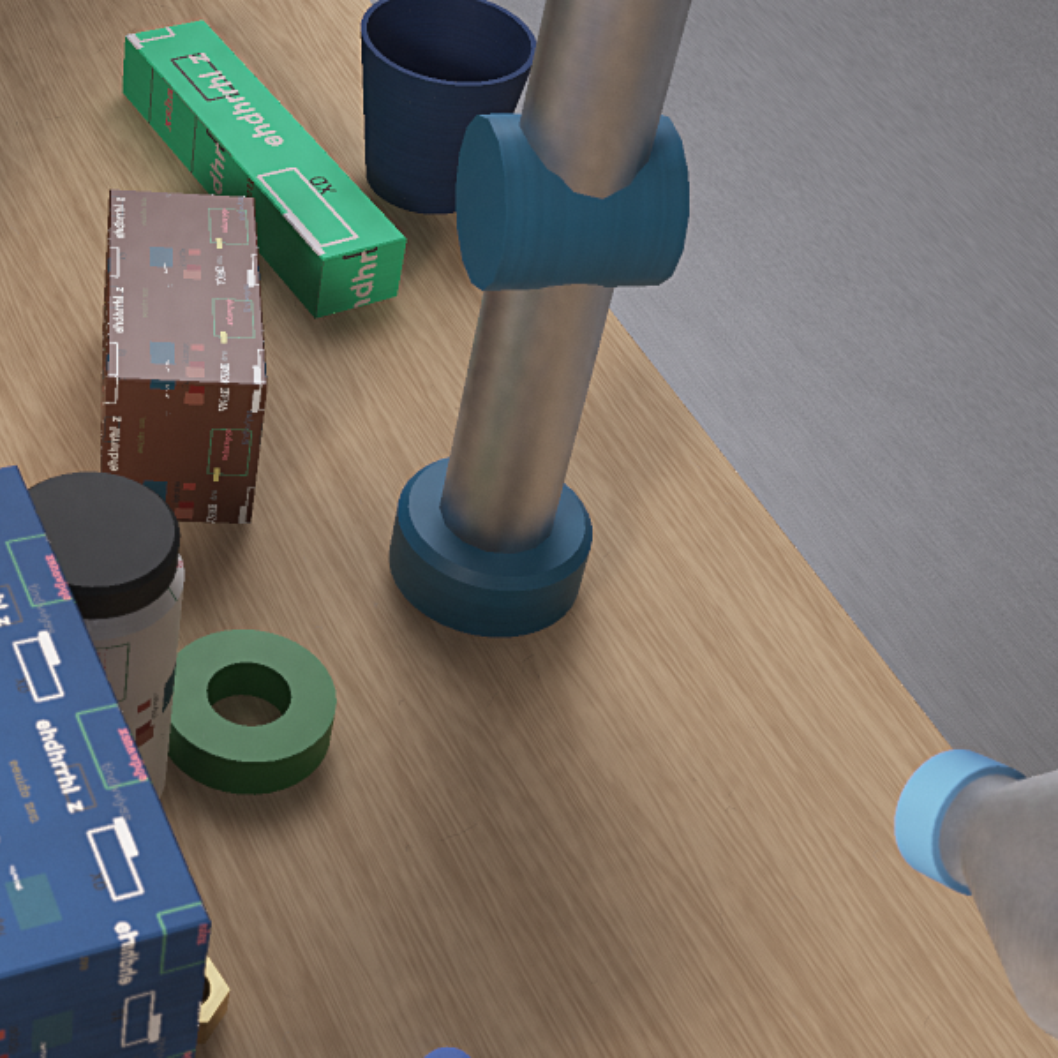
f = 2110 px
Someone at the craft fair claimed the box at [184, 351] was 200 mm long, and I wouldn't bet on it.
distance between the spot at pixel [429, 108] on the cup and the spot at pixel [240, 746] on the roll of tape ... 374 mm.
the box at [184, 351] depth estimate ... 842 mm.
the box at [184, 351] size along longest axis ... 146 mm.
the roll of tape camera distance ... 775 mm.
